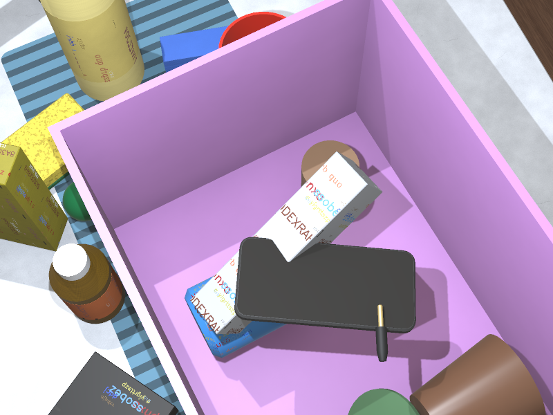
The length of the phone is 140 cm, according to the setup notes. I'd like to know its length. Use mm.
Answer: That 140 cm doesn't fit this picture. I'd estimate 145 mm.
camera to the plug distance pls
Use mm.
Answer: ~669 mm
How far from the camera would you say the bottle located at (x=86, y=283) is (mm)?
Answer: ~760 mm
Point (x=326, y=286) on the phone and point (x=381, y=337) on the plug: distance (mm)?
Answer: ~60 mm
